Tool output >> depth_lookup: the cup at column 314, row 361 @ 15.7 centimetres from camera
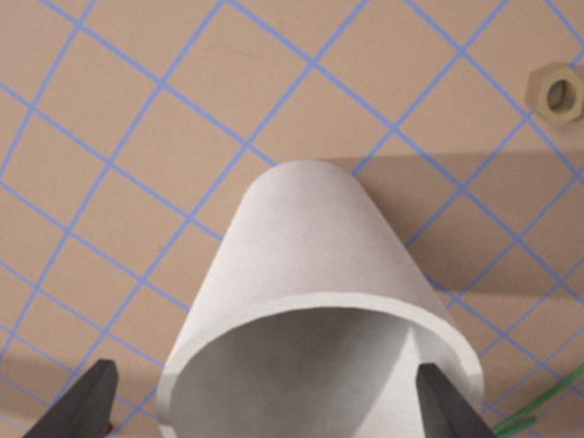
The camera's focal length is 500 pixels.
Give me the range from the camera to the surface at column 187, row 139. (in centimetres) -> 17
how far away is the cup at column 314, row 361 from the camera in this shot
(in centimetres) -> 15.7
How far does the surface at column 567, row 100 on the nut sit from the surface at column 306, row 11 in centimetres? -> 10
